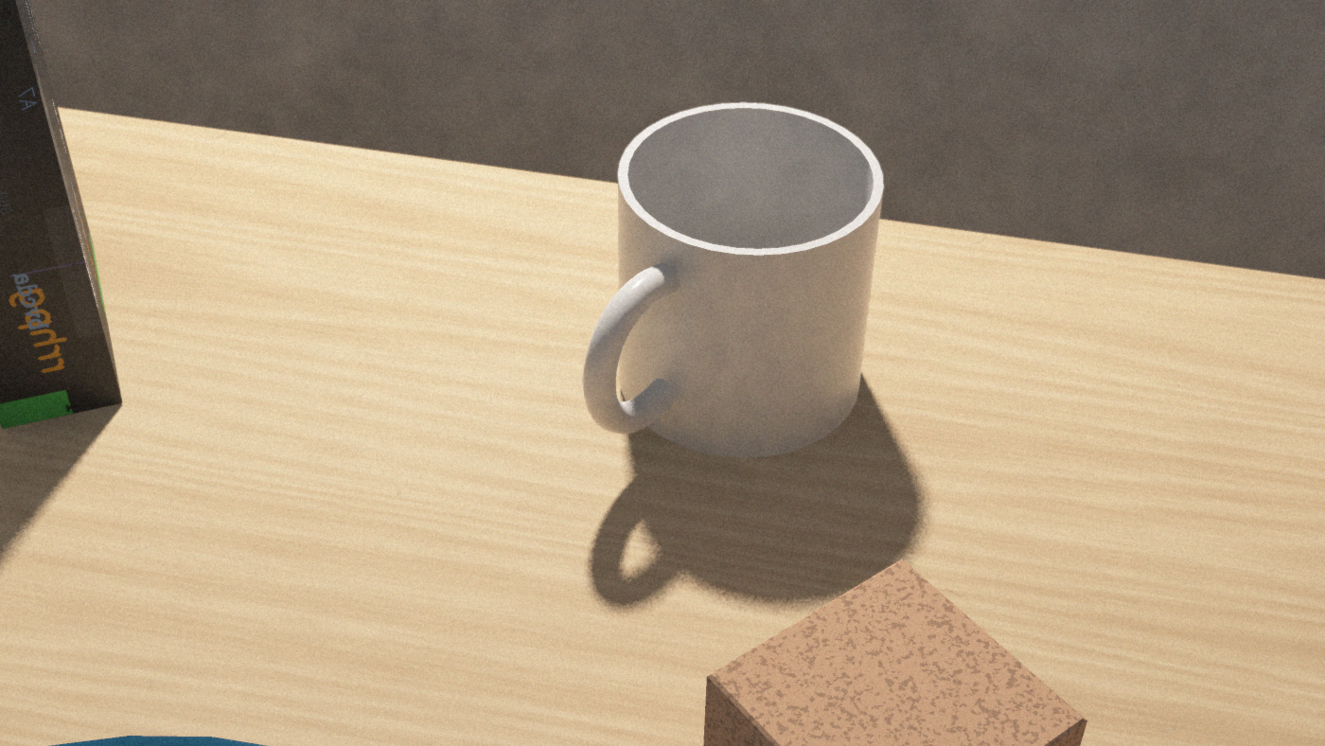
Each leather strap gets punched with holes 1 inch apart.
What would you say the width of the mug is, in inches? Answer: 3.1 inches.
